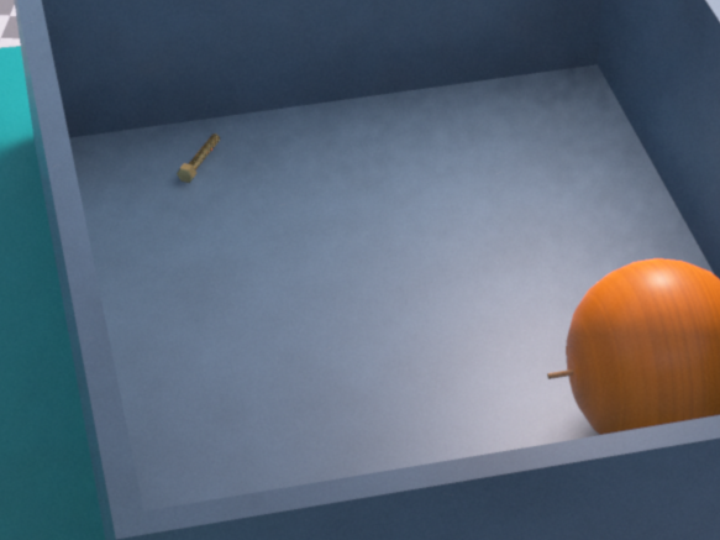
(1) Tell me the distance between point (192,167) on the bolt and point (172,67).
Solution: about 2.2 in
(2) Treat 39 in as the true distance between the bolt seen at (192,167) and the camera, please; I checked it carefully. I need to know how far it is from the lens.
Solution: 39 in
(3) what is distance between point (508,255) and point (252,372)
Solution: about 5.5 in
